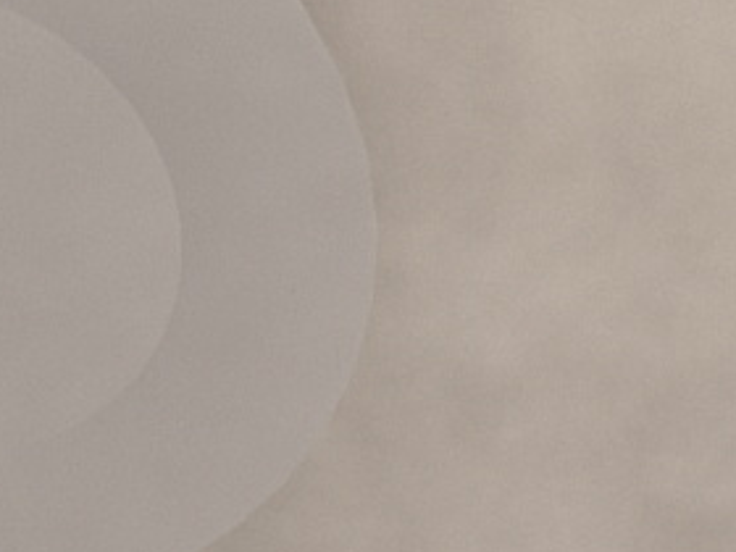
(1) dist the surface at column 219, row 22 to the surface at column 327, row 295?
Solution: 0.084 meters
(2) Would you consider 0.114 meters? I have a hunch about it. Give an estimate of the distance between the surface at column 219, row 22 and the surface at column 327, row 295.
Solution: 0.084 meters
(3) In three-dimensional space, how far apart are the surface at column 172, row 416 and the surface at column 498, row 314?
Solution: 0.103 meters
